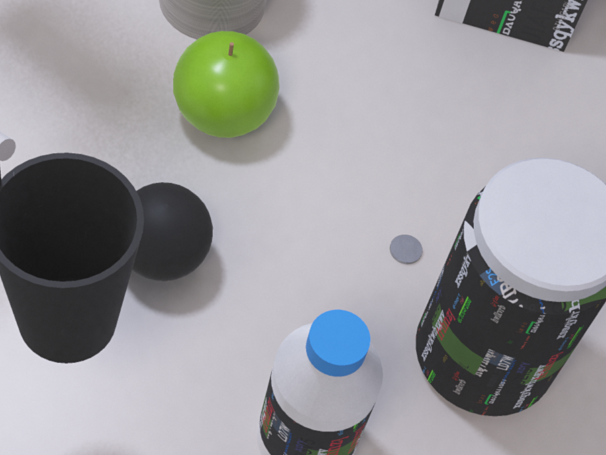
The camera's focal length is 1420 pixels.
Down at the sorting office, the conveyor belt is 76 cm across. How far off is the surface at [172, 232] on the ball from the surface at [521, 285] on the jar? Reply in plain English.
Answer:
I get 20.6 cm.
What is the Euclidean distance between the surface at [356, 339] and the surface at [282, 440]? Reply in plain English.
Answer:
They're about 8.8 cm apart.
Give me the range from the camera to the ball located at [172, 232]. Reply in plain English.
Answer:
About 78.7 cm from the camera.
